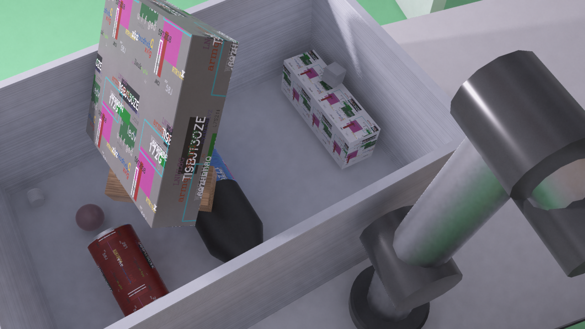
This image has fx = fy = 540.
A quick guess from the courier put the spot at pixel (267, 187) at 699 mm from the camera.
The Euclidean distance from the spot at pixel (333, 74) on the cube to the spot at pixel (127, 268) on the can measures 437 mm.
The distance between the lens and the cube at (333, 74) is 883 mm.
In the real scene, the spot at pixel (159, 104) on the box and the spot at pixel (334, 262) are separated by 333 mm, point to point.
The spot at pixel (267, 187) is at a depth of 888 mm.
